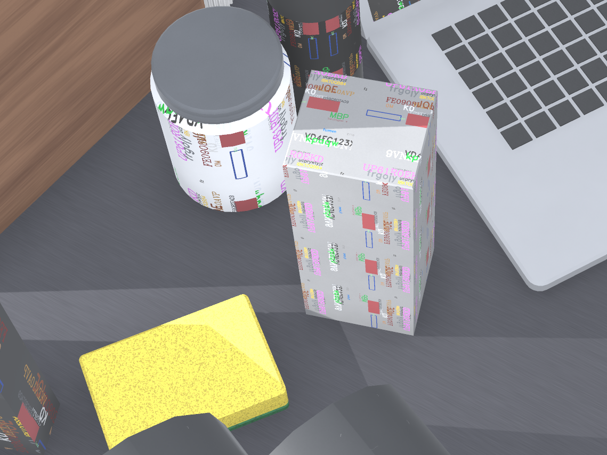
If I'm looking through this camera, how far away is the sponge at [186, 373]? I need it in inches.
34.5 inches

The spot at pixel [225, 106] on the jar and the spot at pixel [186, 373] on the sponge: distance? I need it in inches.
6.6 inches

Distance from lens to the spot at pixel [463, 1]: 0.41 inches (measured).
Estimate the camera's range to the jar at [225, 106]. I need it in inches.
33.8 inches

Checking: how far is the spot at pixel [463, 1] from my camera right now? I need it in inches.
About 40.2 inches, going by the photo. Is 0.41 inches a typo?

